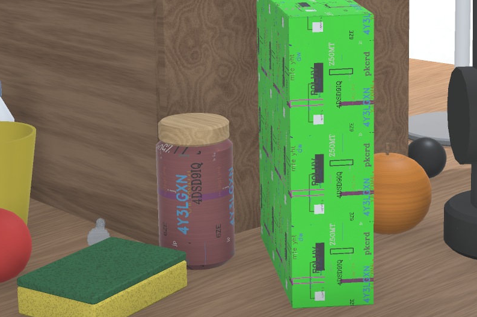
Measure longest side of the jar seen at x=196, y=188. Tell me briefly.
124 mm end to end.
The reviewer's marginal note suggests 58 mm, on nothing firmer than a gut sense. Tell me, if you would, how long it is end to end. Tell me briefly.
Around 124 mm long.
